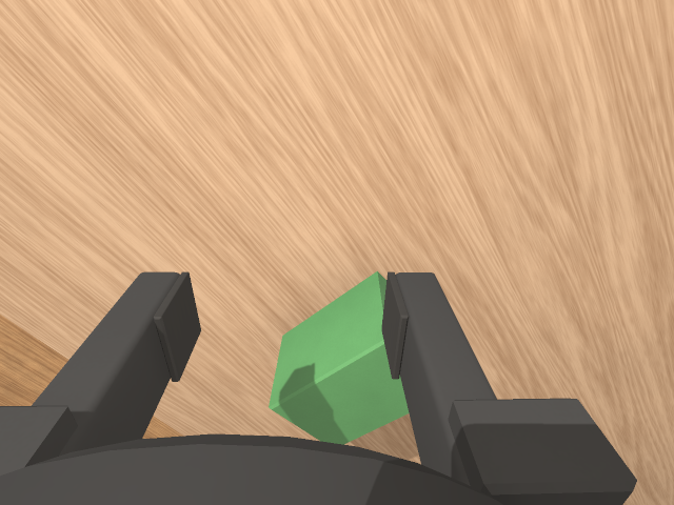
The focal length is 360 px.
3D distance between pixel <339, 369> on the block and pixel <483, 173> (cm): 11.8
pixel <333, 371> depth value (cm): 17.2
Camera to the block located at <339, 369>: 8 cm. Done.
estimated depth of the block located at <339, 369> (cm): 8
